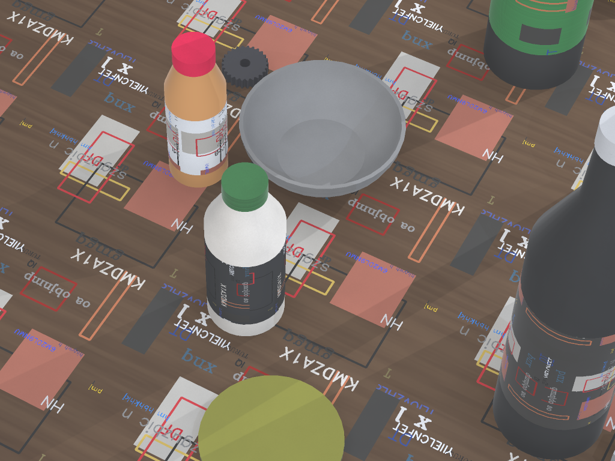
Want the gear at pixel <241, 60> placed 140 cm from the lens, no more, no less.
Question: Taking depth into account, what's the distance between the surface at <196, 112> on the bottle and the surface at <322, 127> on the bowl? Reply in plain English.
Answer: Around 13.4 cm, point to point.

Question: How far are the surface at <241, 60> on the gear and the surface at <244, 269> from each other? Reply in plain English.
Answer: approx 25.7 cm

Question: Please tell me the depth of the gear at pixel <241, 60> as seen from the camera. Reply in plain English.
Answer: Maybe 131.1 cm.

